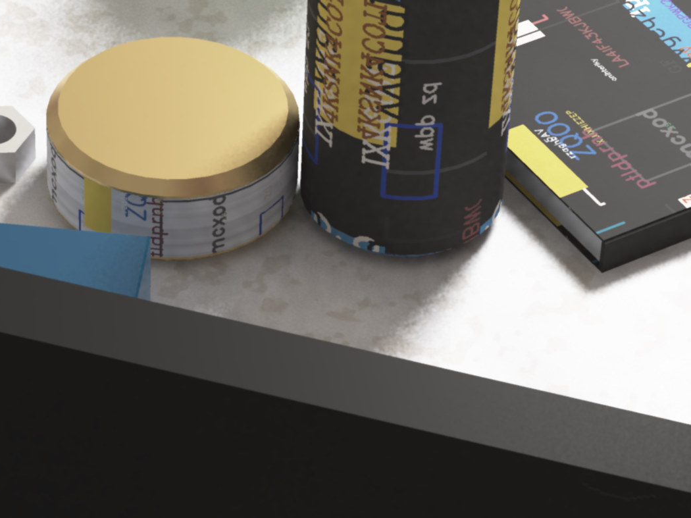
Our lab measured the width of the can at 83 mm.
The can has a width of 83 mm.
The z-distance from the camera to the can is 1138 mm.
